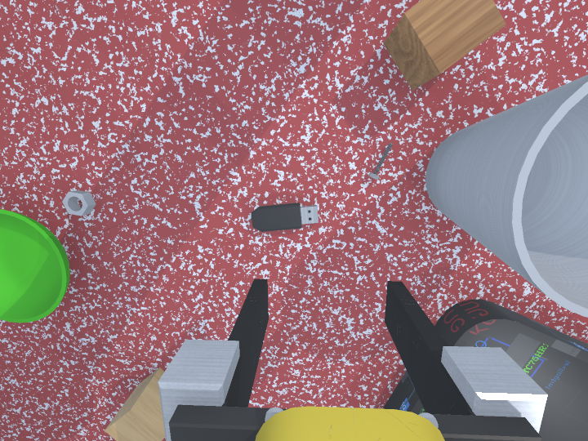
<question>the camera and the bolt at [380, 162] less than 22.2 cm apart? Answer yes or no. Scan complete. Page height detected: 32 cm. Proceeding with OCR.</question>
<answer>yes</answer>
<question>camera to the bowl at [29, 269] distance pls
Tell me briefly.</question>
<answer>Looks like 22 cm.</answer>
